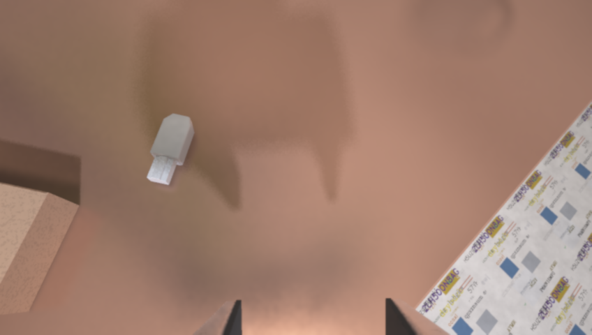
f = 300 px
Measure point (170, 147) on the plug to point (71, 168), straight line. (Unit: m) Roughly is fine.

about 0.06 metres

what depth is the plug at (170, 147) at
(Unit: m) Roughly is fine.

about 0.19 metres

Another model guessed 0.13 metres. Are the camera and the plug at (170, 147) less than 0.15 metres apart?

no

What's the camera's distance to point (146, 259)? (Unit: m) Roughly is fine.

about 0.17 metres

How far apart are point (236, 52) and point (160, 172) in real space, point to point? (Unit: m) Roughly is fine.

about 0.11 metres

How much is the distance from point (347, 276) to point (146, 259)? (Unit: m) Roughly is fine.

about 0.12 metres

